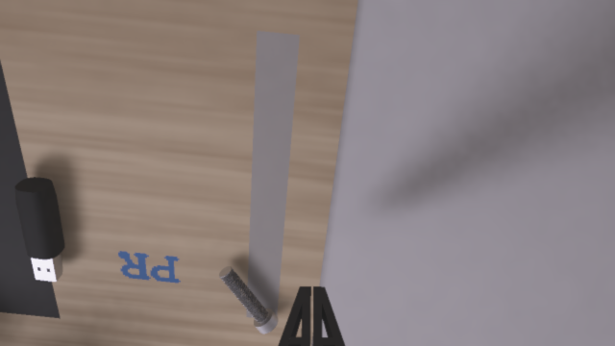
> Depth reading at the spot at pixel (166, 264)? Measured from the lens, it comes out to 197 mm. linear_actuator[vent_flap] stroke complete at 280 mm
The answer is 197 mm.
